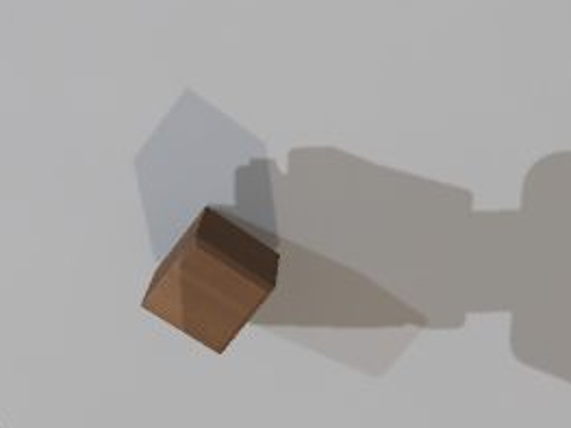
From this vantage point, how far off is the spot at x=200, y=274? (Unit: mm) 171 mm
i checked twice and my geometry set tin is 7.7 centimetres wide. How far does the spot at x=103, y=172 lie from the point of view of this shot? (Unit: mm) 183 mm
